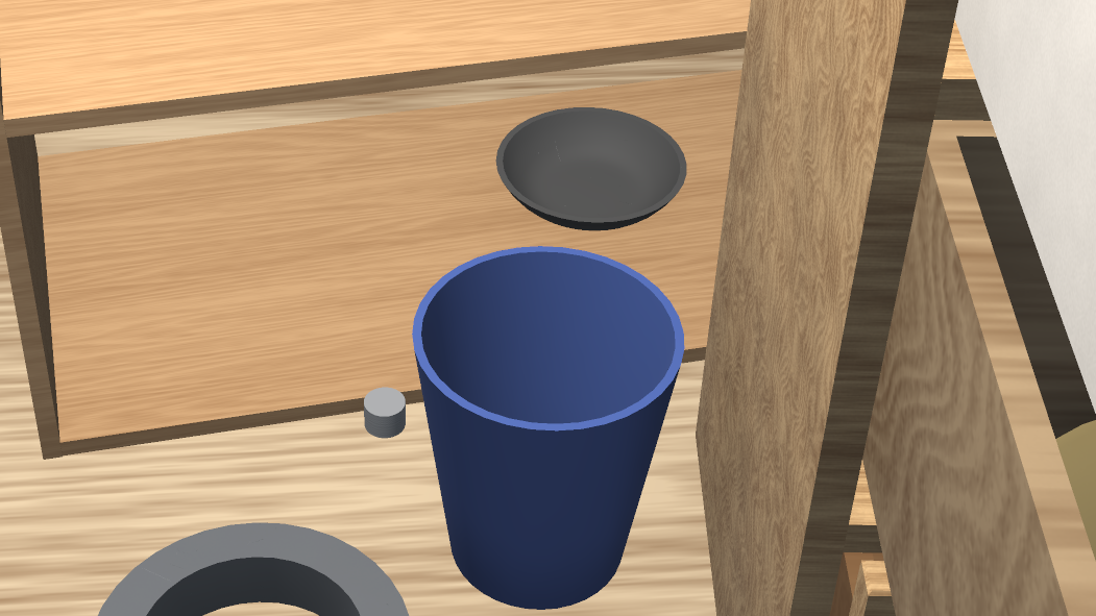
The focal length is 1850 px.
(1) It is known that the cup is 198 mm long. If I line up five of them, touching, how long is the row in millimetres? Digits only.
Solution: 990
